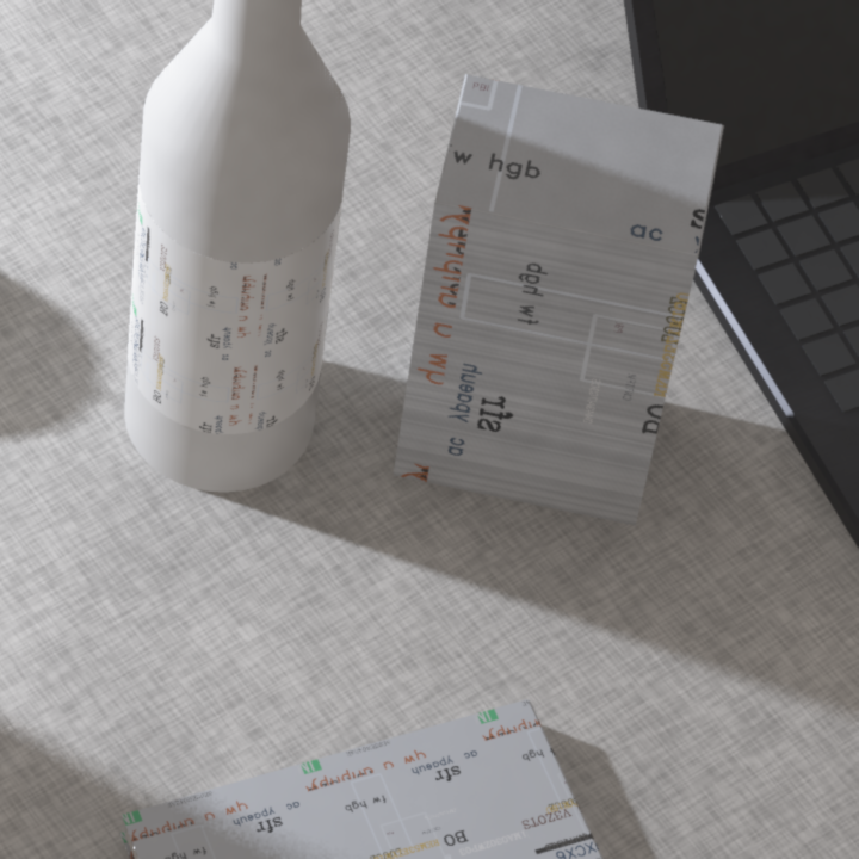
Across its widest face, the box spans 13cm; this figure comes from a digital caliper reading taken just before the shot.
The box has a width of 13cm.
